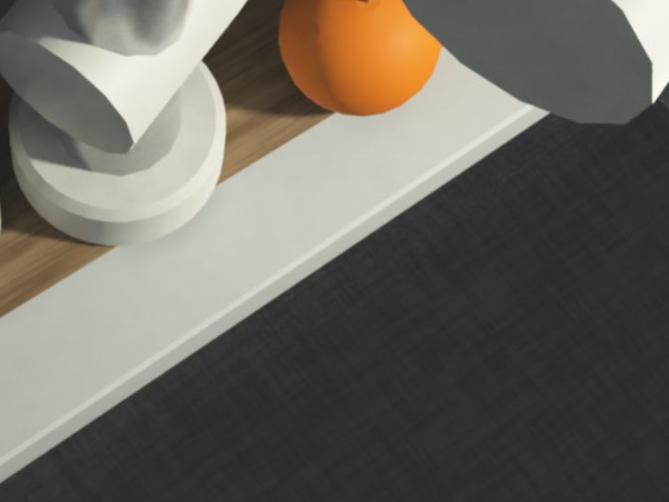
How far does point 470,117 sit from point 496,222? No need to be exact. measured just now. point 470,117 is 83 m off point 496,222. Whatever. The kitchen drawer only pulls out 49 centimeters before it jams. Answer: 83 m can't be right. It looks like about 83 centimeters.
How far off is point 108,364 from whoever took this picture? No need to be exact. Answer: 100 centimeters
